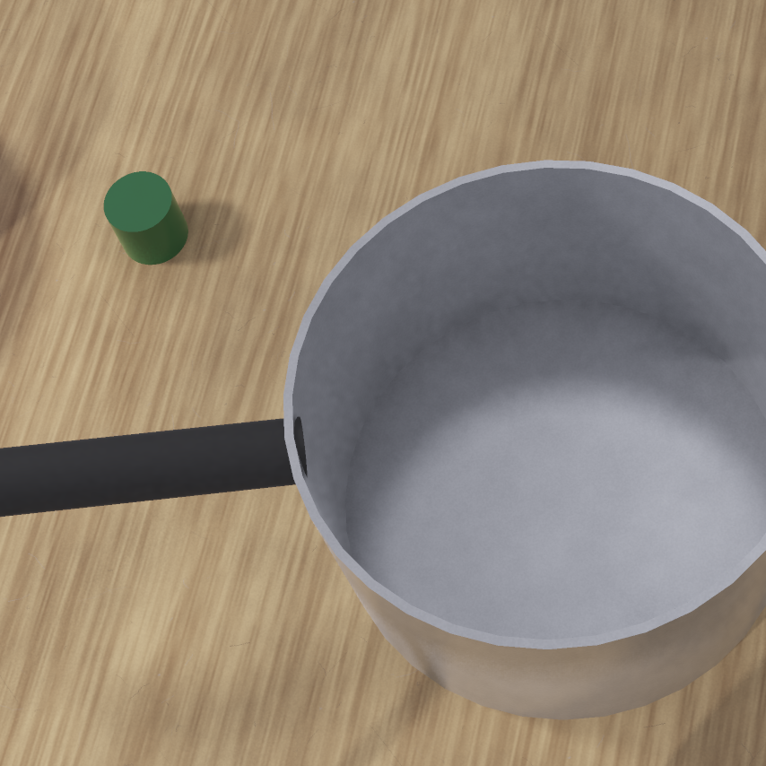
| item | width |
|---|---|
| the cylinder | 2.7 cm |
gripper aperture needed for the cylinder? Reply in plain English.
2.7 cm

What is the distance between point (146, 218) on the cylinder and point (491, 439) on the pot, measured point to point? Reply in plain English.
Straight line: 16.2 cm.

